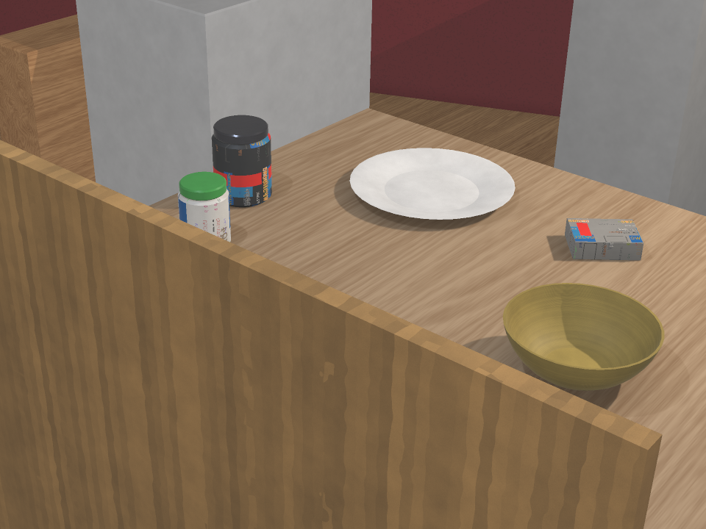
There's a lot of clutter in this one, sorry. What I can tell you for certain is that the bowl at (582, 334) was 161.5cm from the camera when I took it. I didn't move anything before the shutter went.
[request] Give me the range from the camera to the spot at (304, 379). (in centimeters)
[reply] 105.7
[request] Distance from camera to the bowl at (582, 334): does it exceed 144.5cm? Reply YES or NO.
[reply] YES.
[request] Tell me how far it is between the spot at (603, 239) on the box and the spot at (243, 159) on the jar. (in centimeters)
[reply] 63.6
